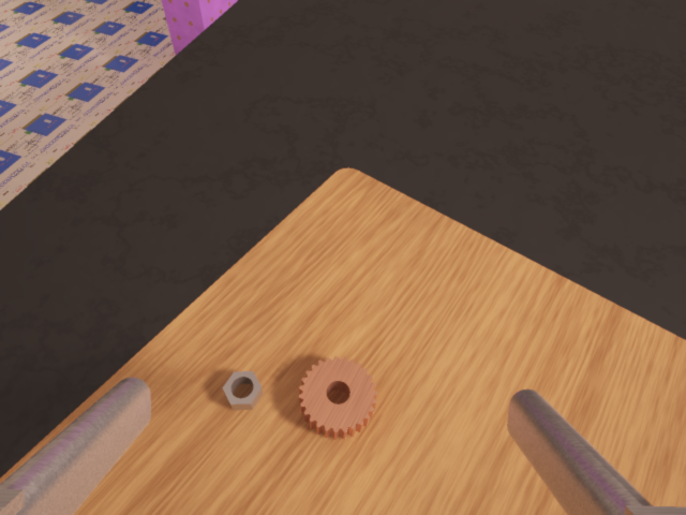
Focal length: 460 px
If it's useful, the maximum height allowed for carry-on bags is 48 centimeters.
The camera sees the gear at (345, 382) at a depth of 22 centimeters.
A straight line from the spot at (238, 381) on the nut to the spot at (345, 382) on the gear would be 5.3 centimeters long.
